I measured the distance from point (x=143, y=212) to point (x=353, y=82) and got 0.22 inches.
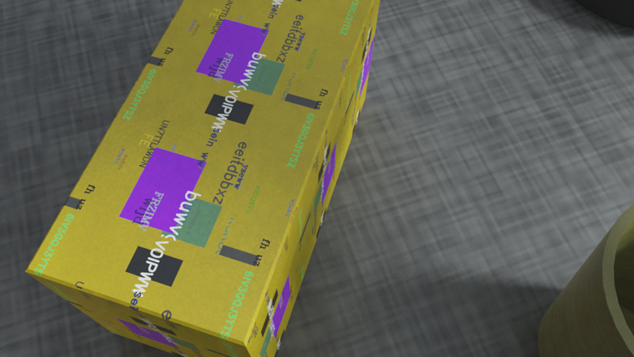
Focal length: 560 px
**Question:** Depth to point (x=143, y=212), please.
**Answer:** Looks like 6.1 inches.

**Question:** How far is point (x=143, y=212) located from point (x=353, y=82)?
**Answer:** 0.22 inches can't be right. It looks like about 3.5 inches.

